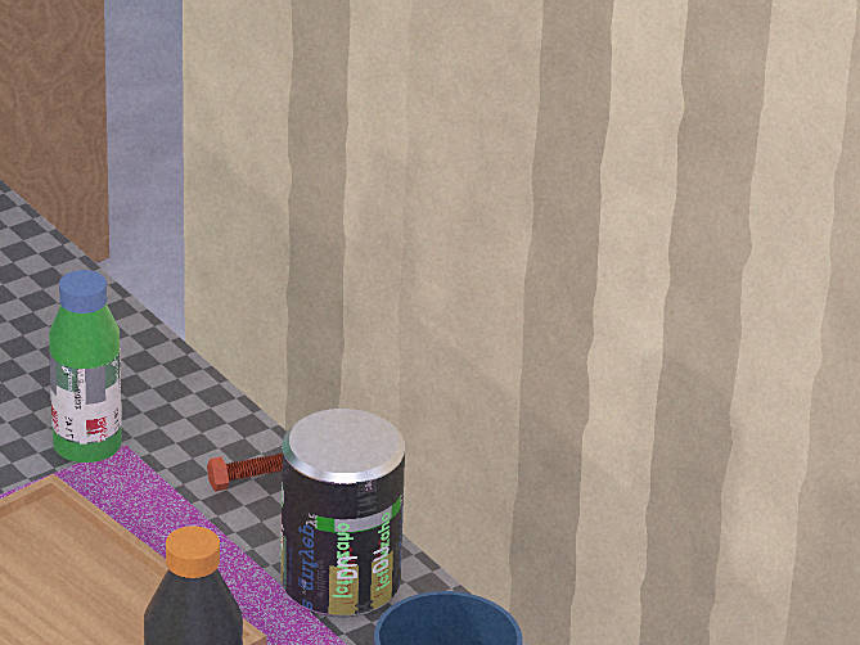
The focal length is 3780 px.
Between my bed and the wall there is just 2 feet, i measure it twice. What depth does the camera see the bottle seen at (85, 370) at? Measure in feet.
About 8 feet.
